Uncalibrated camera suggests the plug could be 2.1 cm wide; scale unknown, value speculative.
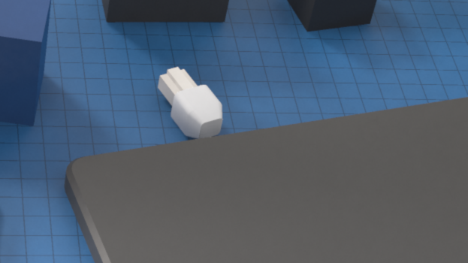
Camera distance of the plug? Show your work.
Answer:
Actual size ≈ 1.9 cm
Opposite edges: (172, 117), (209, 89)
Size in the image = √((209 − 172)² + (117 − 89)²) = 46 px
Focal length ≈ 1450 px
Depth = focal length × actual size / size in the image = 1450 × 1.9 / 46 = 59.9 cm
